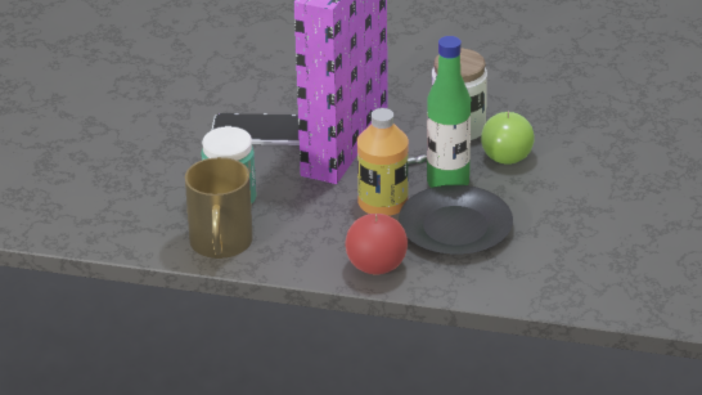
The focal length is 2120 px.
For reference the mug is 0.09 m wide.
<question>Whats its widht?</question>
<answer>0.09 m</answer>
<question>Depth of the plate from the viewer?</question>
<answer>Depth: 3.21 m.</answer>
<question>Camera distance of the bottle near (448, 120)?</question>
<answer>That's 3.19 m.</answer>
